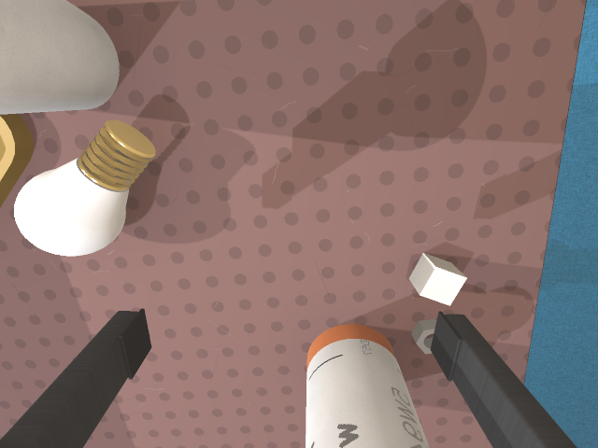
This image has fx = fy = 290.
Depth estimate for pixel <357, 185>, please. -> Pixel <357, 185> is at a depth of 17.3 cm.
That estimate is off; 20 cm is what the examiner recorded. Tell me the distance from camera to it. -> The camera depth at pixel <357, 185> is 20 cm.
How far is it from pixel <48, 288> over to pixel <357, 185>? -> Straight-line distance, pixel <48, 288> to pixel <357, 185>: 25.6 cm.
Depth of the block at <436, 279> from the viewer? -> The range from the camera to the block at <436, 279> is 19.5 cm.
